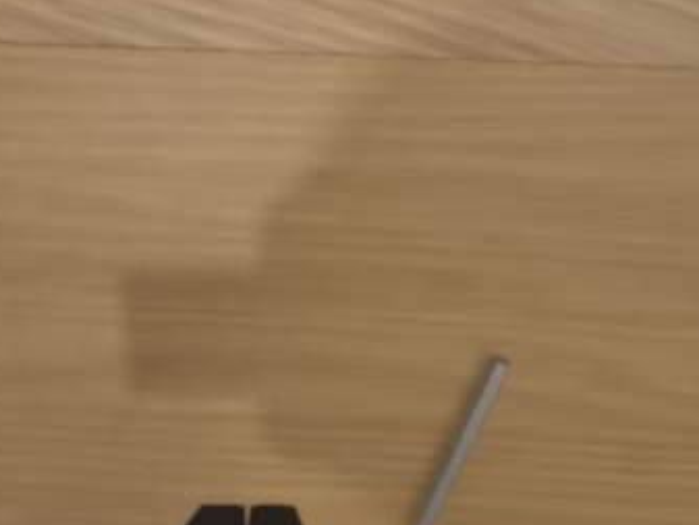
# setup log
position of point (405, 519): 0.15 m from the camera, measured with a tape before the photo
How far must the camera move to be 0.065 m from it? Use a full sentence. Going by the figure you gave, it's 0.085 m.
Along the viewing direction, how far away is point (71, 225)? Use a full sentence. Point (71, 225) sits 0.133 m from the camera.
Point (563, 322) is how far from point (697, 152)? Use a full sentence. Point (697, 152) and point (563, 322) are 0.031 m apart.
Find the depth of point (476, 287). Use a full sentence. The range from the camera to point (476, 287) is 0.138 m.
